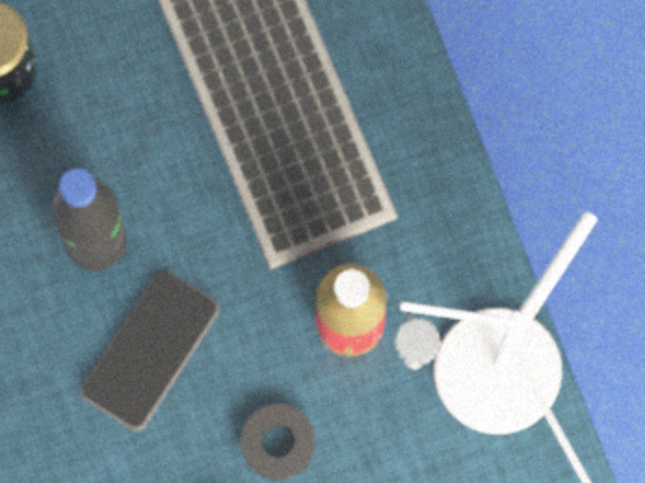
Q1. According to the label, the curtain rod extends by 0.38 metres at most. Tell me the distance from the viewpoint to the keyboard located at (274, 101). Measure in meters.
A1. 2.95 metres.

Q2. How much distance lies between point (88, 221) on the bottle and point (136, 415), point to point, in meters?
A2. 0.22 metres.

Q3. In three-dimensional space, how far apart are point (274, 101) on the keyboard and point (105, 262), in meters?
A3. 0.23 metres.

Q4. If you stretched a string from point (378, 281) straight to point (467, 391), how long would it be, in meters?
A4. 0.17 metres.

